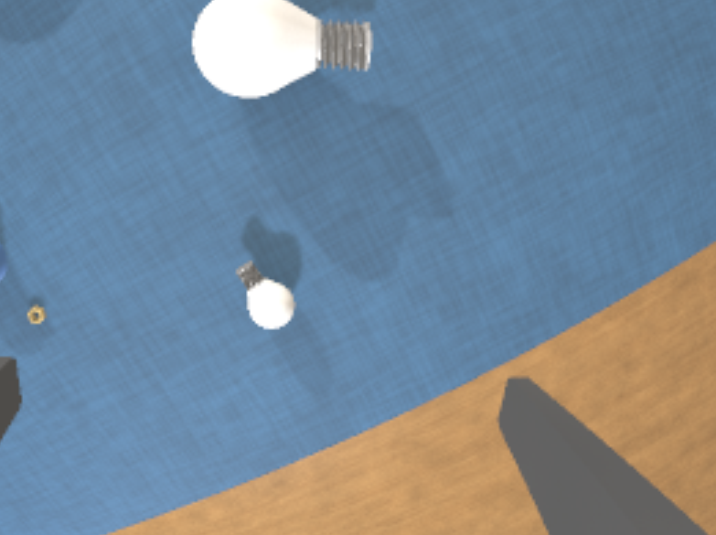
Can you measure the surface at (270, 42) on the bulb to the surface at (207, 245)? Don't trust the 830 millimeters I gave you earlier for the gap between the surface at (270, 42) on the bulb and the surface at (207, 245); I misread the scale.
About 127 millimeters.
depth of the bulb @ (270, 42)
About 258 millimeters.
